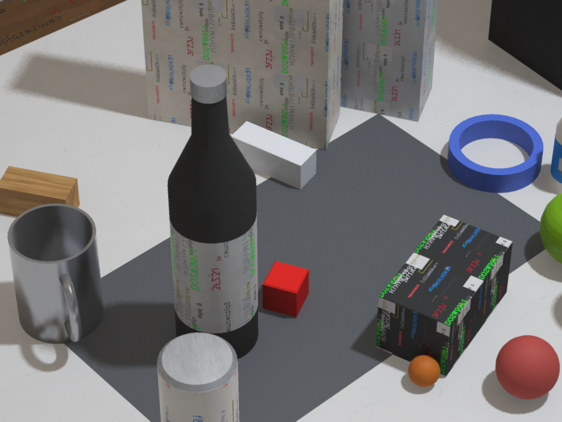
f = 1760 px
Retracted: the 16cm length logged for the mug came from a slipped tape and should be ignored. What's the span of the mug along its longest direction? It's about 13cm long.
